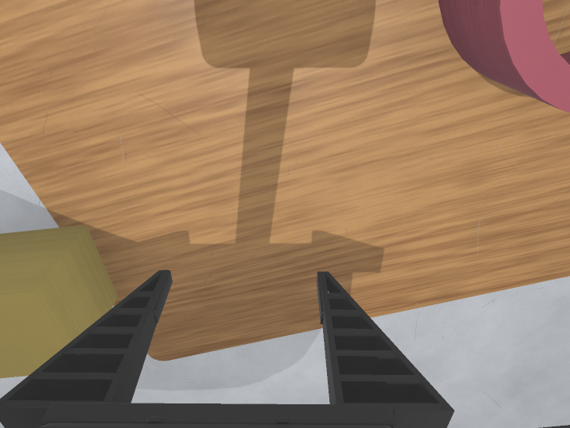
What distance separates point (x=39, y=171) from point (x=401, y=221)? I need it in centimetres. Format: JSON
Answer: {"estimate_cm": 18.5}
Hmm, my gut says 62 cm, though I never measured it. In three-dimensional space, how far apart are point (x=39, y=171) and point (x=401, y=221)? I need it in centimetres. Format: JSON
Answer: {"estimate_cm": 18.5}
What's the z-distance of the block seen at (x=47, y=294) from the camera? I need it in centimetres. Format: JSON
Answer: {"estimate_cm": 16.6}
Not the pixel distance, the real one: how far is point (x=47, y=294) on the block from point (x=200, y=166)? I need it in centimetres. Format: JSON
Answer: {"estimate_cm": 8.8}
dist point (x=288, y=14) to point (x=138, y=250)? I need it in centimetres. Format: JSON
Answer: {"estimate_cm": 14.2}
